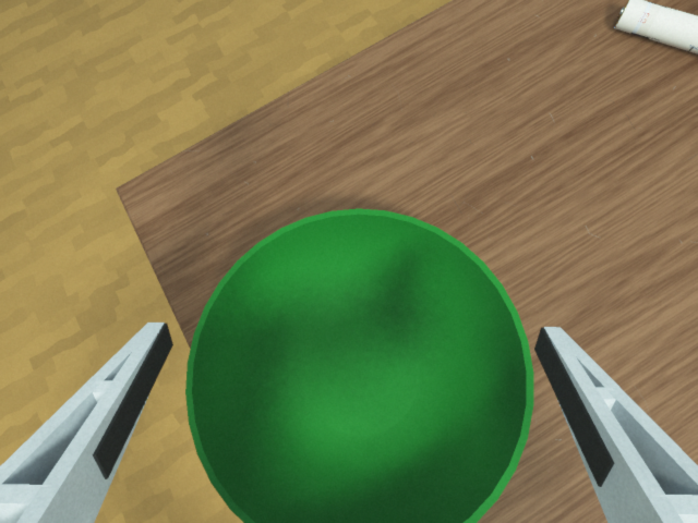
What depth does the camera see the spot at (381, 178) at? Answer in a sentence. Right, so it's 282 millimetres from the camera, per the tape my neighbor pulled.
The spot at (381, 178) sits 282 millimetres from the camera.
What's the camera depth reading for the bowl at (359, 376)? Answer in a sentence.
In camera coordinates, the bowl at (359, 376) has a depth of 242 millimetres.
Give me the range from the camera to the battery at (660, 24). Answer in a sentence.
The distance between the lens and the battery at (660, 24) is 279 millimetres.
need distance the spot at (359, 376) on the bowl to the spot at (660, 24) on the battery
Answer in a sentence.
In the real scene, the spot at (359, 376) on the bowl and the spot at (660, 24) on the battery are separated by 285 millimetres, point to point.
